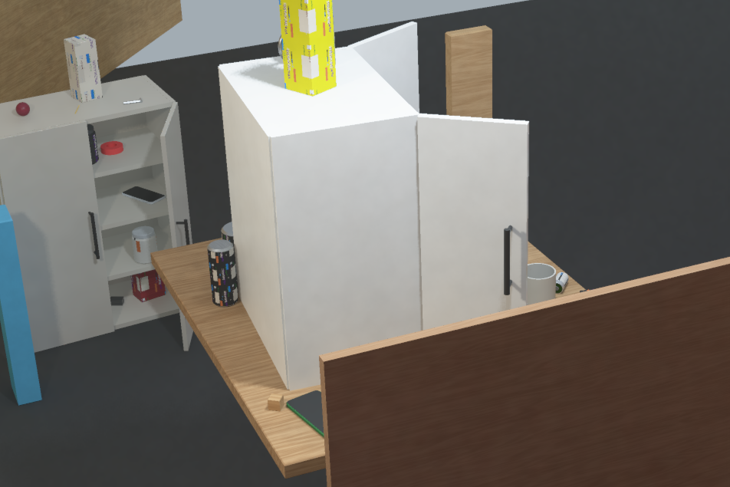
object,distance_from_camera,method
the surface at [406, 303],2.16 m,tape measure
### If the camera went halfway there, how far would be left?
1.08 m.

